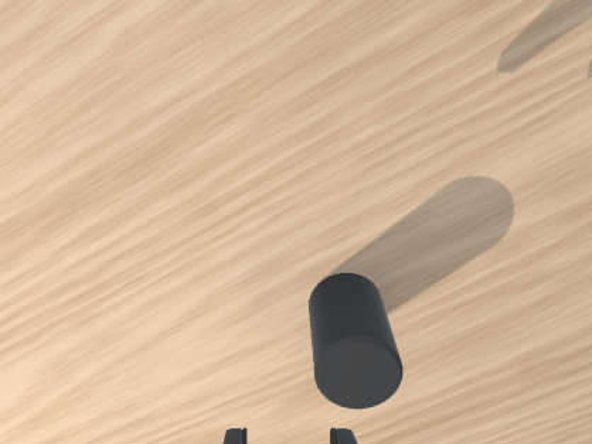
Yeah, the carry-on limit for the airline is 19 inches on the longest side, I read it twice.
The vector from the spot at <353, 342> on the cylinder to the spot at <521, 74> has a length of 4 inches.
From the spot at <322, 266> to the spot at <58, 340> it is 4 inches.
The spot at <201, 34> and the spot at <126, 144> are 2 inches apart.
